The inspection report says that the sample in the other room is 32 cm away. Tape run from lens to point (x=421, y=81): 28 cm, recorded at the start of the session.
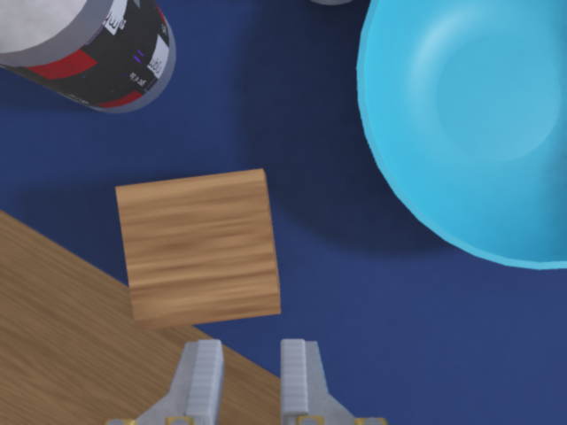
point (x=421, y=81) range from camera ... 28 cm
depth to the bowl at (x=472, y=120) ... 28 cm
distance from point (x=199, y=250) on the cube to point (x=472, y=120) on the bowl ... 19 cm
